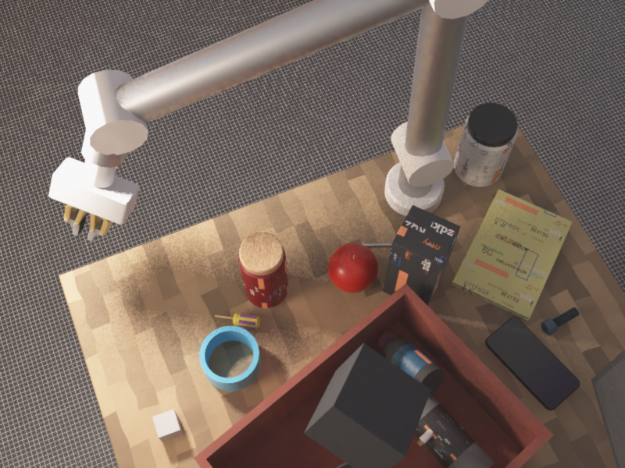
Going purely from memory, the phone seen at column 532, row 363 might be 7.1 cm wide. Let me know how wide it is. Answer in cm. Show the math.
Distance from the camera: about 129.2 cm
Edge pixels: (517, 378), (547, 348)
Apparent size = sqrt((547 - 517)^2 + (378 - 348)^2) = 42 px
Focal length: about 810 px
Physical size = distance from the camera * apparent size / focal length = 129.2 * 42 / 810 = 6.7 cm
